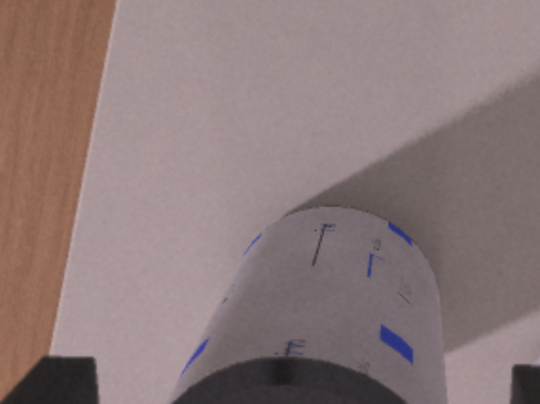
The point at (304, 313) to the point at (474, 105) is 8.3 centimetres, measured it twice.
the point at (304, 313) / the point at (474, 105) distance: 8.3 centimetres
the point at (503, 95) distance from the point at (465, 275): 5.3 centimetres
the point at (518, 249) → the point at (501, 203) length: 1.4 centimetres
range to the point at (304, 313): 15.9 centimetres
